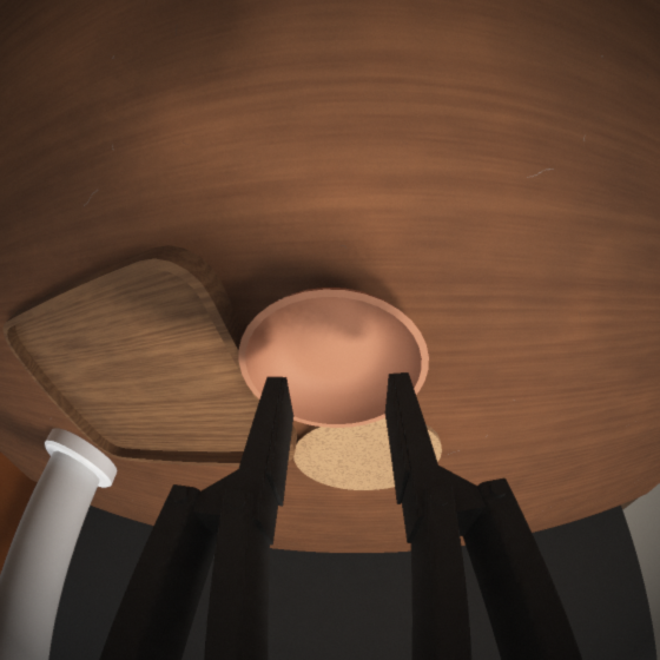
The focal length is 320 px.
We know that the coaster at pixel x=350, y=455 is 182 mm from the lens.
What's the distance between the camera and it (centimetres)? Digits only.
18.2

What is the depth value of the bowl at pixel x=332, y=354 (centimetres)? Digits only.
13.3

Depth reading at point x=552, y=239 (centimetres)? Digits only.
9.8

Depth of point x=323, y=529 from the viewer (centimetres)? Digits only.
29

